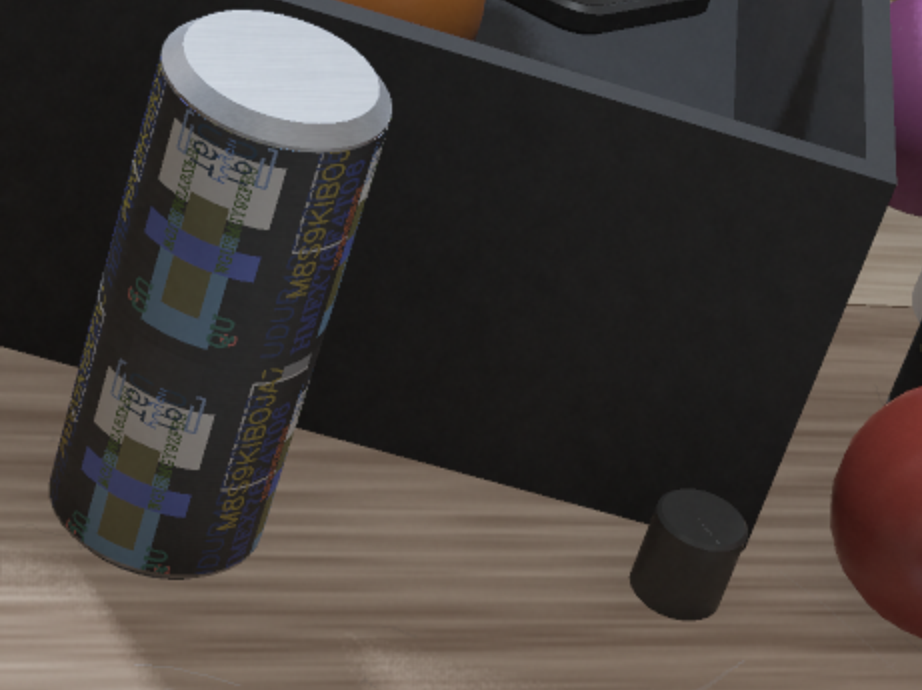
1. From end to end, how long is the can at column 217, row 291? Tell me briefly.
Approximately 13.9 centimeters.
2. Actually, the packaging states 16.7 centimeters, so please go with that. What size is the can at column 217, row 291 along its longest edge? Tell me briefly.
It's 16.7 centimeters long.
